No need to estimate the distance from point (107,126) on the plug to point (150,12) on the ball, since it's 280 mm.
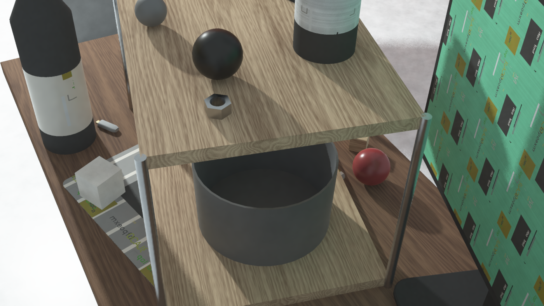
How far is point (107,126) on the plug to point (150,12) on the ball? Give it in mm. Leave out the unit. 280
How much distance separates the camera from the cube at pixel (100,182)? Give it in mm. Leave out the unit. 716
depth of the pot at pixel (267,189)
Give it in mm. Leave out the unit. 744
